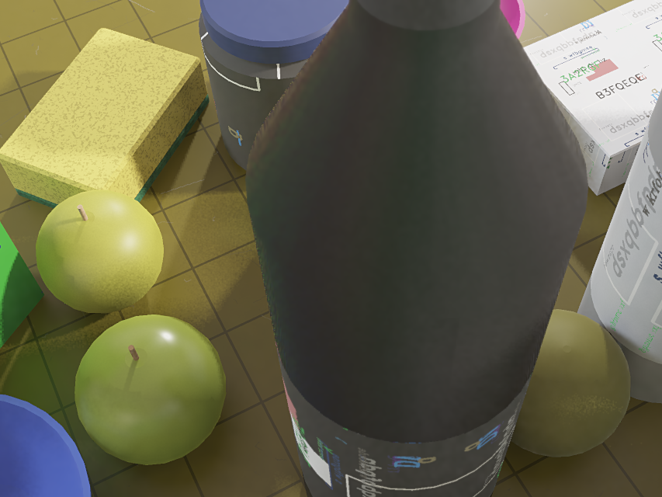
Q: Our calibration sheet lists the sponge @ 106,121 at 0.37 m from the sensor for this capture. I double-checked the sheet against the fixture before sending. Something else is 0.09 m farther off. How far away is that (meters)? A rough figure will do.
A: 0.46 m
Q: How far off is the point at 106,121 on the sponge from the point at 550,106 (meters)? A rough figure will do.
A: 0.25 m
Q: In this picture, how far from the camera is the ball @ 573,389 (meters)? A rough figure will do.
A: 0.28 m
